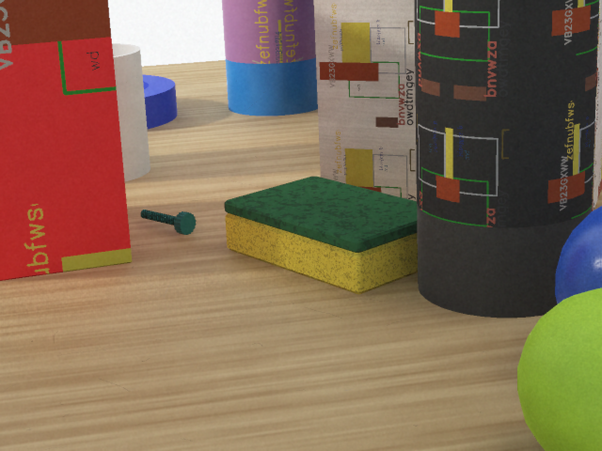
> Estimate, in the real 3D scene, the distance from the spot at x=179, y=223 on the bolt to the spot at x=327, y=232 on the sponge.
Around 11.3 centimetres
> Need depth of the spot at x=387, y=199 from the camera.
Around 57.4 centimetres
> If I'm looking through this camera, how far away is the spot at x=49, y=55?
Around 53.9 centimetres
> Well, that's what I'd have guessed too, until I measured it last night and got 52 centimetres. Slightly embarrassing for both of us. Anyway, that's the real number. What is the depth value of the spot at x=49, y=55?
52 centimetres
